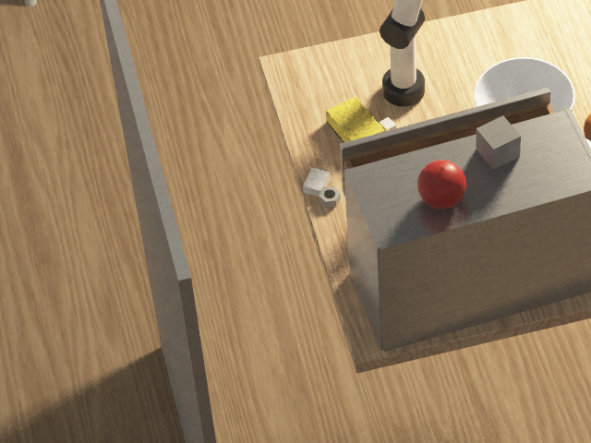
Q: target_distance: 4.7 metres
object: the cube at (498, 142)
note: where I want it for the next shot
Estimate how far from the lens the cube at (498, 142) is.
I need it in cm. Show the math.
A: True size ≈ 6.9 cm
Endpoints: (479, 151), (517, 132)
Size in pixels = √((517 - 479)² + (151 - 132)²) = 42 px
Focal length ≈ 2200 px
Depth = focal length · true size / size in pixels = 2200 · 6.9 / 42 = 361.4 cm
